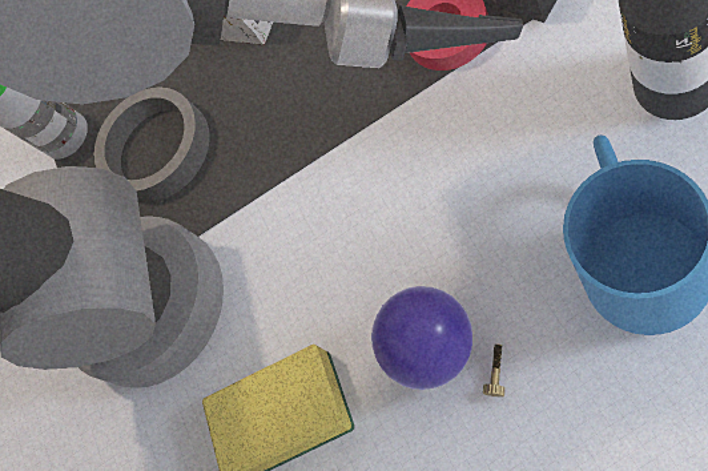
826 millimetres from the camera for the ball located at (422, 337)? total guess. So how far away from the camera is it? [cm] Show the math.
Real span ≈ 6.4 cm
Edges: (371, 337), (471, 337)
Apparent span = 471 − 371 = 100 px
Focal length ≈ 870 px
Depth = focal length × real span ÷ apparent span = 870 × 6.4 ÷ 100 = 55.7 cm
